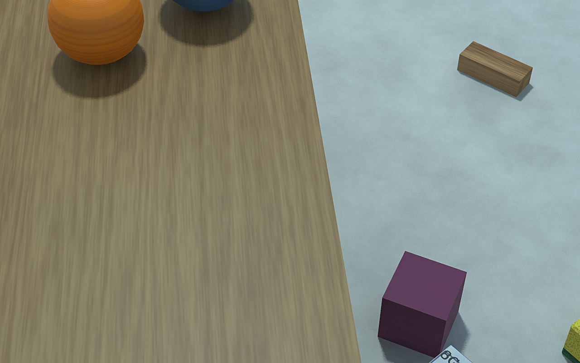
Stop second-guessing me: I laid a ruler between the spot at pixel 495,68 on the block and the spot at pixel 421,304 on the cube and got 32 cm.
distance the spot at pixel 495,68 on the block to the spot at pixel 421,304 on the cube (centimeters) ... 32
